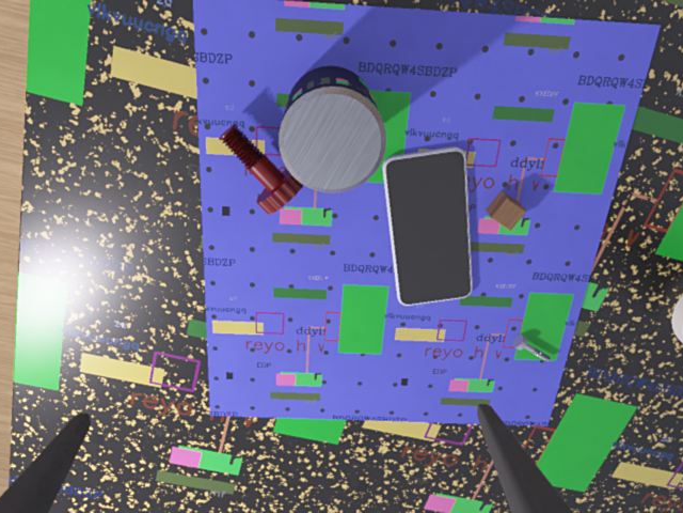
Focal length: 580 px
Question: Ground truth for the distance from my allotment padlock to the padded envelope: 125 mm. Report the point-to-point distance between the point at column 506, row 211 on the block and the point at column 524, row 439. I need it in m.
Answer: 0.297

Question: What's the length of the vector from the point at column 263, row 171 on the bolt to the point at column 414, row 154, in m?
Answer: 0.133

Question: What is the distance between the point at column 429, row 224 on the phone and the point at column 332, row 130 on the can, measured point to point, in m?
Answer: 0.176

